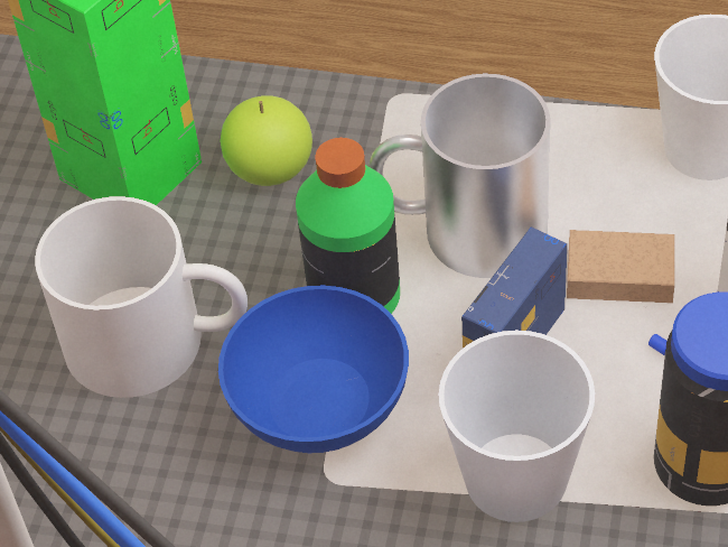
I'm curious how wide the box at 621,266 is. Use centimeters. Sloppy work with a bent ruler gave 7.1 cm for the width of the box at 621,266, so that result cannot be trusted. Just about 4.7 cm.
